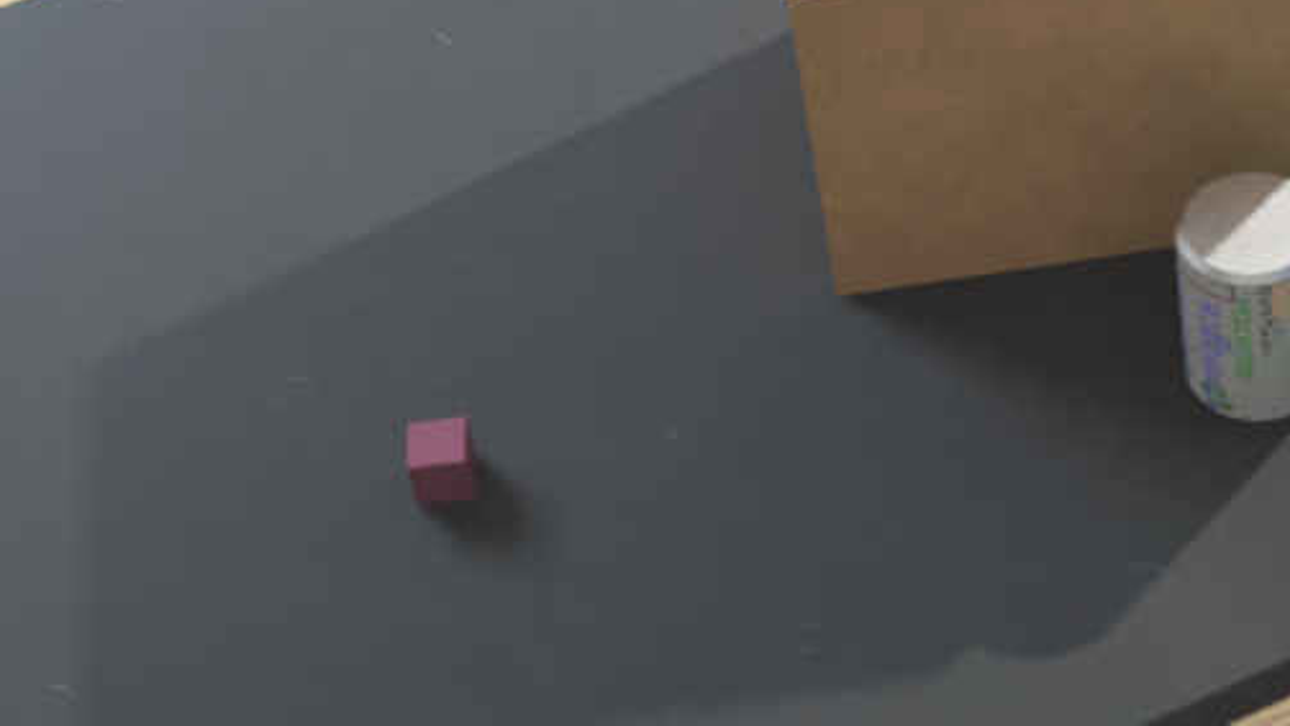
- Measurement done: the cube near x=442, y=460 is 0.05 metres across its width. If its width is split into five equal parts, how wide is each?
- It works out to 0.01 metres.
